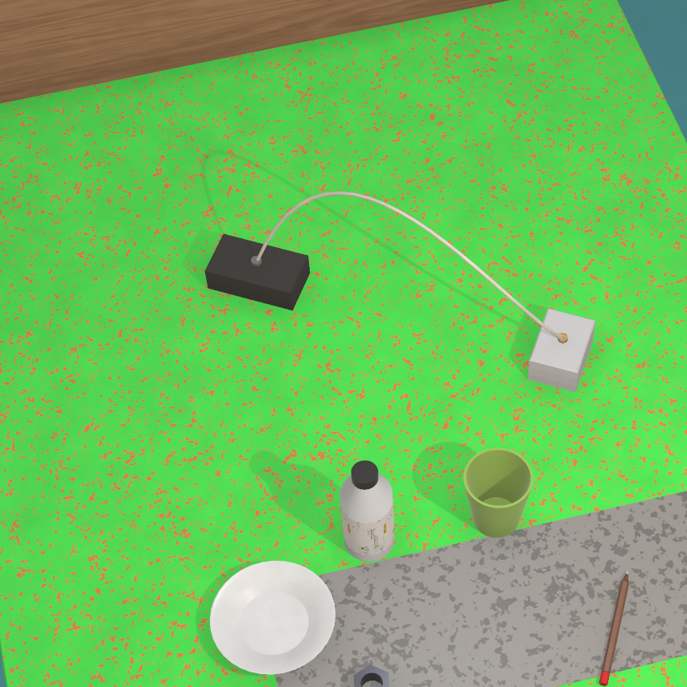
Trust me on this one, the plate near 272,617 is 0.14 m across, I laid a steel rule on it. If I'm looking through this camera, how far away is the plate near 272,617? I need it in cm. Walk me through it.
Actual size = 14.0 cm, as given
Edges: (210, 617), (335, 617)
Size in the image = 335 − 210 = 125 px
Focal length ≈ 1750 px
Distance = focal length × actual size / size in the image = 1750 × 14.0 / 125 = 196.0 cm
